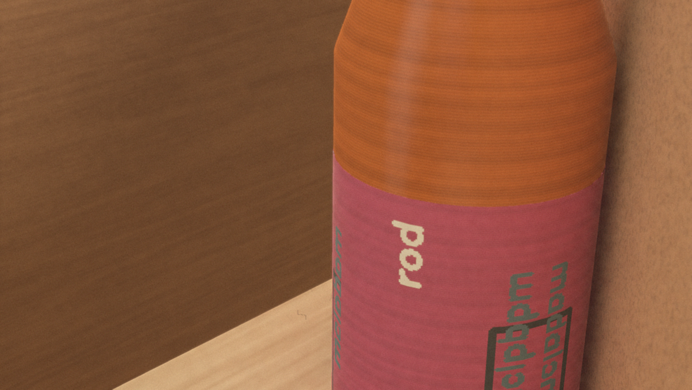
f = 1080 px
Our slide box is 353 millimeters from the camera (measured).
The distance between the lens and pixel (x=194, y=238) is 785 millimeters.
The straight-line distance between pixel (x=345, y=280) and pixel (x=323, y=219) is 650 millimeters.
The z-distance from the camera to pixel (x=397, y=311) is 229 millimeters.
